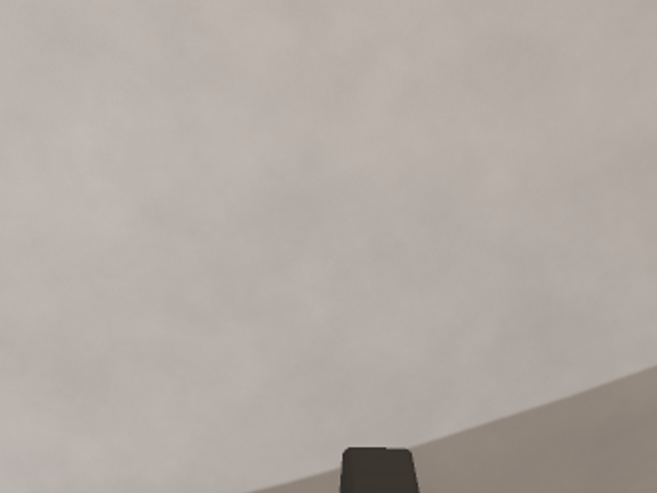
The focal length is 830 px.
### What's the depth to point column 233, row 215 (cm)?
approx. 42.5 centimetres

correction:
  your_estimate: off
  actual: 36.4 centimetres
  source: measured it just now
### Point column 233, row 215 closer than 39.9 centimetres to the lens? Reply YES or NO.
YES

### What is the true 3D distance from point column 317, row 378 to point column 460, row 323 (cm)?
approx. 7.3 centimetres

